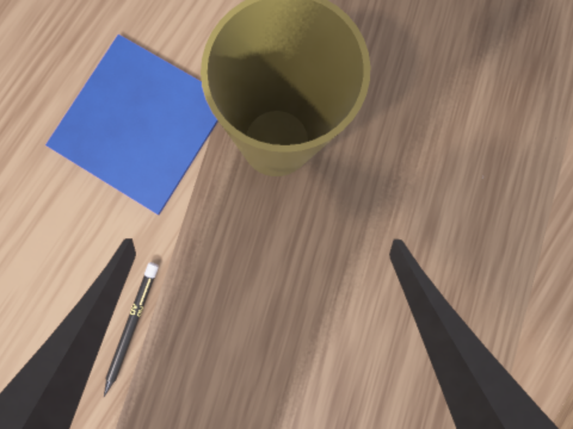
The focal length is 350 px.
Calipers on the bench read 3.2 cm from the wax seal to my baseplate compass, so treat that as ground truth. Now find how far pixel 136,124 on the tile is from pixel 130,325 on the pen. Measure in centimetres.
Somewhere around 15.1 cm.
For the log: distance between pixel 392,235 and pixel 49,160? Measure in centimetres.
Around 26.9 cm, point to point.
